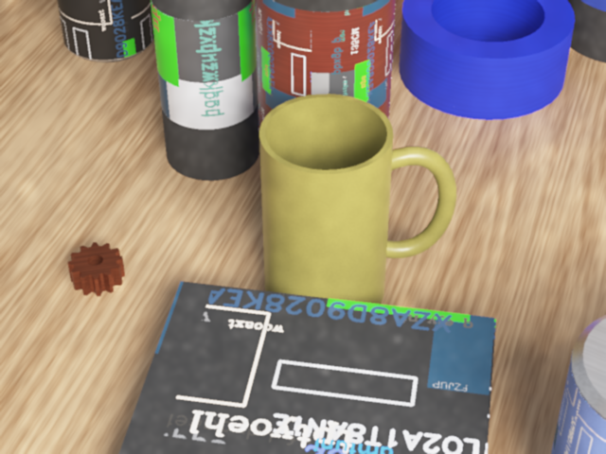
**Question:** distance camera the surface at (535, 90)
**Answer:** Relative to the camera, the surface at (535, 90) sits at a depth of 78.7 centimetres.

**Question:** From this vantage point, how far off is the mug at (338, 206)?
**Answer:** The mug at (338, 206) sits 59.1 centimetres from the camera.

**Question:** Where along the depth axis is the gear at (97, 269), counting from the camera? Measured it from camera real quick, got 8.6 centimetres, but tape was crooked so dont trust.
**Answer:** The distance from the camera to the gear at (97, 269) is 66.7 centimetres.

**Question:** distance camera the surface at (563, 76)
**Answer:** Along the camera's viewing axis, the surface at (563, 76) is 81.1 centimetres out.

